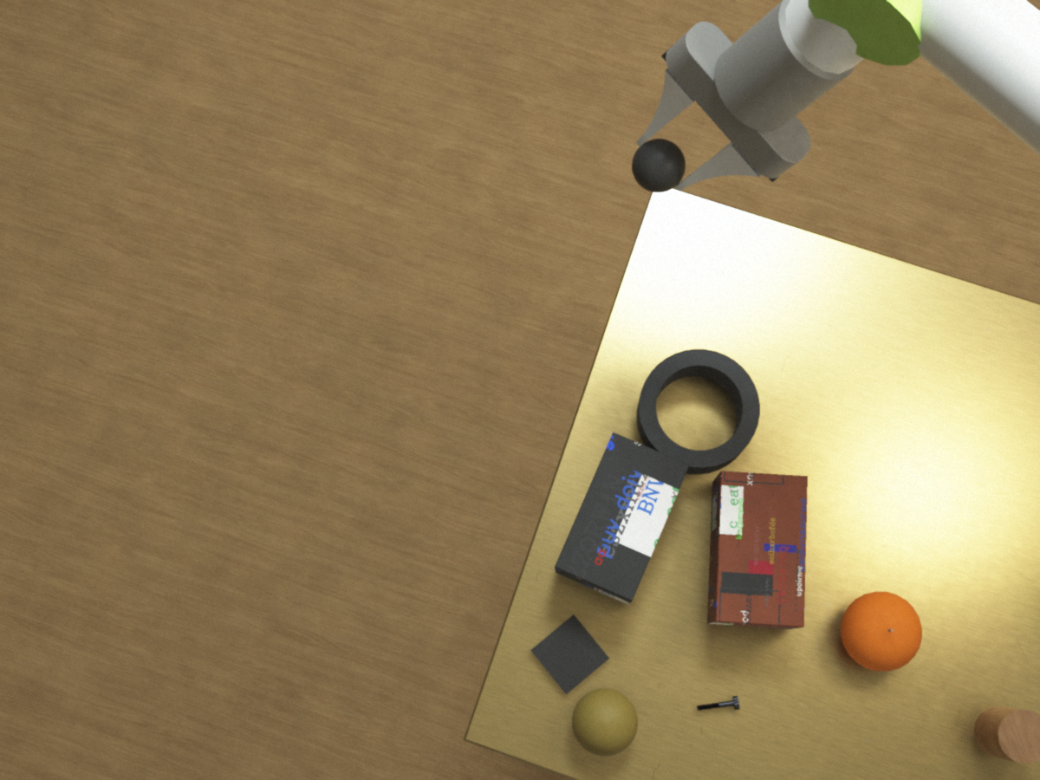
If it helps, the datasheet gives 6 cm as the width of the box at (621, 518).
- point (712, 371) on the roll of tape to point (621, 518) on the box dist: 14 cm
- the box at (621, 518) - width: 6 cm
